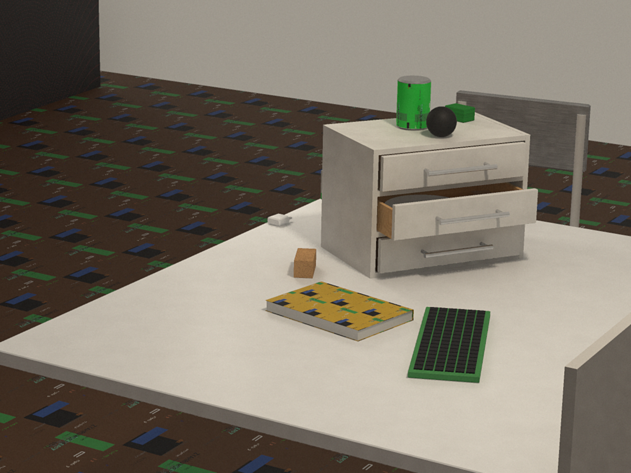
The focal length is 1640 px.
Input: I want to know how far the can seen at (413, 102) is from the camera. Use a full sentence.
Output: The camera sees the can seen at (413, 102) at a depth of 11.8ft.
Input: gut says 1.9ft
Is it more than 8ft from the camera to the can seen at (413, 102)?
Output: yes
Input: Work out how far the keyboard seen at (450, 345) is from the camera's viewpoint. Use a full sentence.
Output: Seen from the camera, the keyboard seen at (450, 345) lies at a depth of 10.2ft.
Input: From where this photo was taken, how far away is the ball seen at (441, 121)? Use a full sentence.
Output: The ball seen at (441, 121) has a depth from the camera of 11.5ft.
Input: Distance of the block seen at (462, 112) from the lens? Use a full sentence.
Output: The camera depth at the block seen at (462, 112) is 12.1ft.
